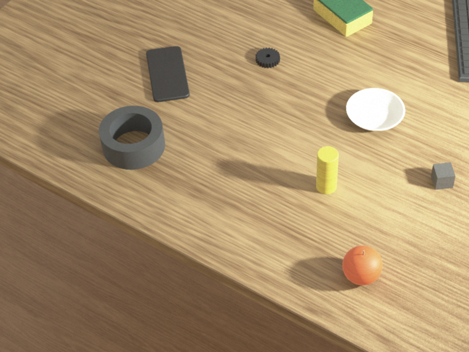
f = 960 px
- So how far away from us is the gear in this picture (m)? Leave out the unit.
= 1.89
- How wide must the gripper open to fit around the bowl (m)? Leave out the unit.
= 0.11
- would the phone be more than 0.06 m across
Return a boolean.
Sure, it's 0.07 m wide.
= true
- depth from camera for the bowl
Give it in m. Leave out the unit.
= 1.83
